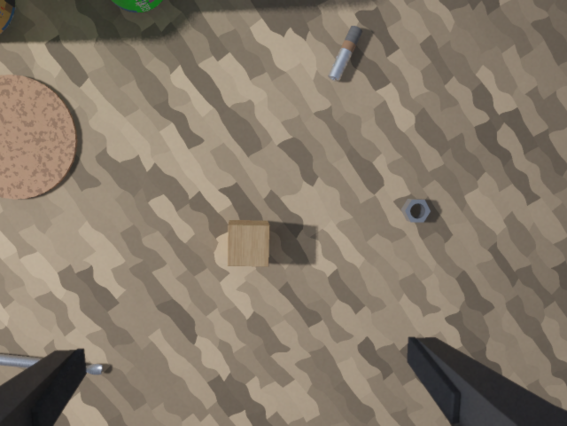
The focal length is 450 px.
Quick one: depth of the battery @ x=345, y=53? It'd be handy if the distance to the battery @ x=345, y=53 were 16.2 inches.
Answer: 14.6 inches
